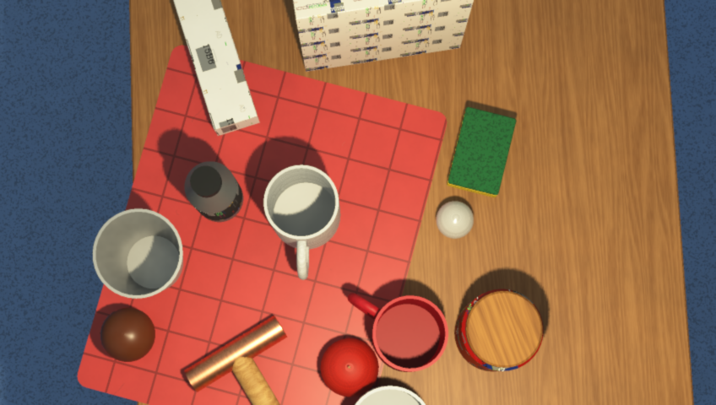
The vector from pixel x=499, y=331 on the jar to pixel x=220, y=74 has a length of 1.3 feet.
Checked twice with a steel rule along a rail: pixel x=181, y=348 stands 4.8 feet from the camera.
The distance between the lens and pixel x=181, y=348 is 4.8 feet.
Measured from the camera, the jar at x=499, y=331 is 4.4 feet away.
